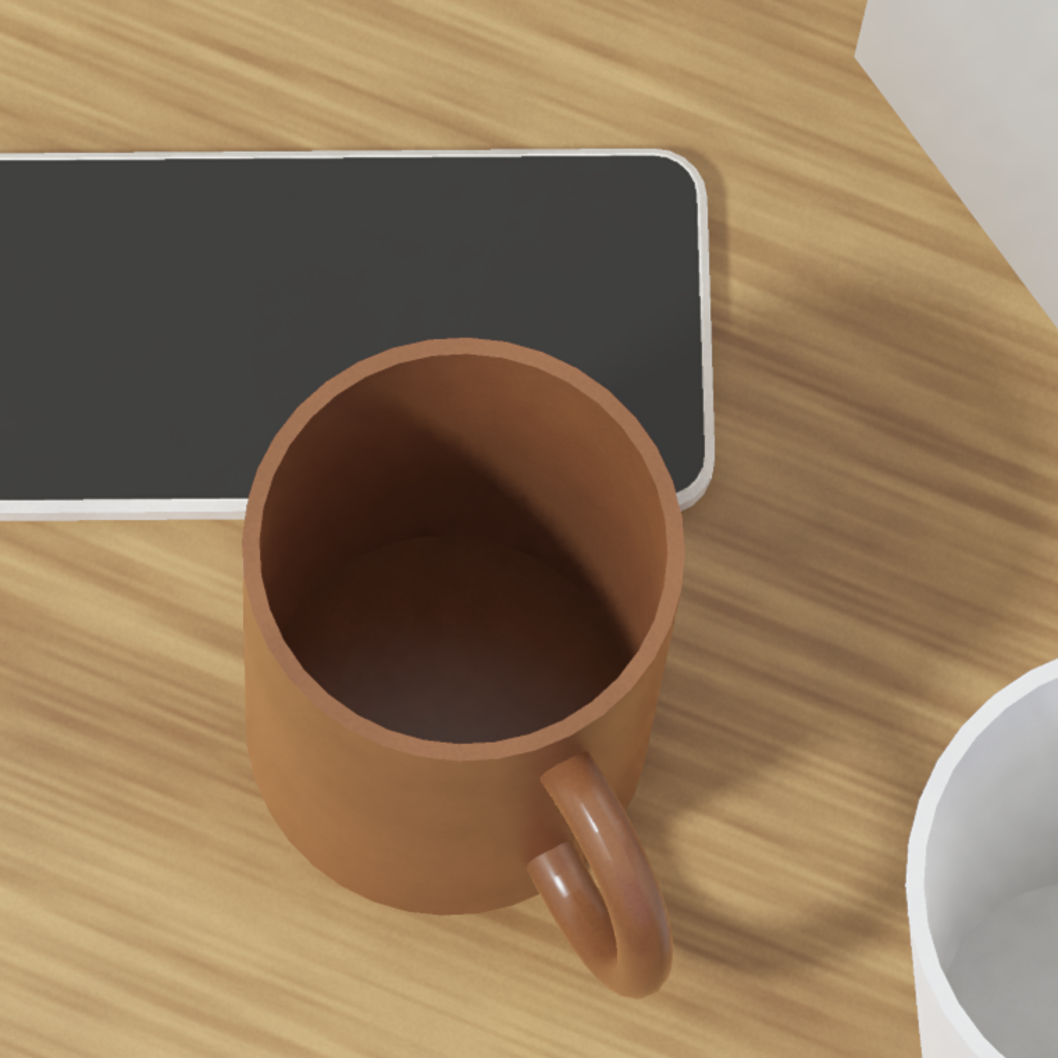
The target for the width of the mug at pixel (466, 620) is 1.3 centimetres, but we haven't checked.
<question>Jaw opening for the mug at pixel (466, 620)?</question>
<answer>around 7.5 centimetres</answer>
